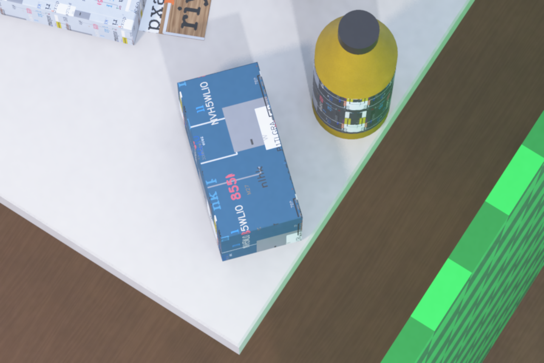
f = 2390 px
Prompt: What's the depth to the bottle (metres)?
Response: 1.76 metres.

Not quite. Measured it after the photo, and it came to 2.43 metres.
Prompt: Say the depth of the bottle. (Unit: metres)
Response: 2.43 metres.

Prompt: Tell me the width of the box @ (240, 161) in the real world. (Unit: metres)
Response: 0.1 metres.

